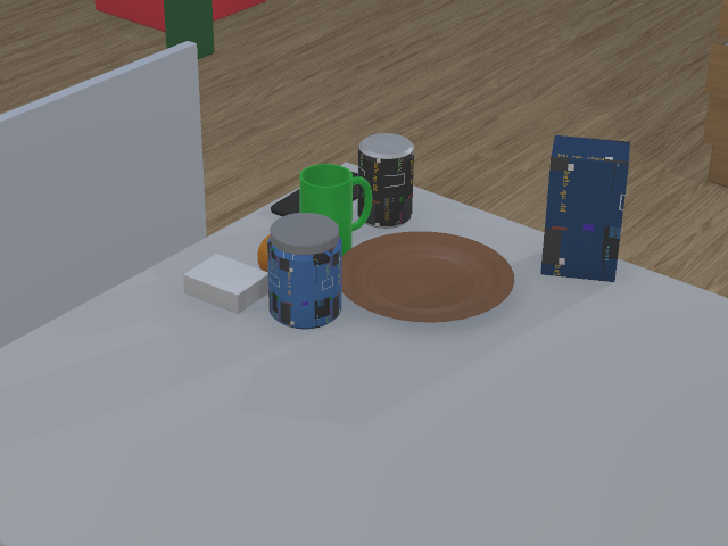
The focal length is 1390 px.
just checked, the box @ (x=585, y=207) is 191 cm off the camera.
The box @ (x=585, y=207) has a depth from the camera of 191 cm.
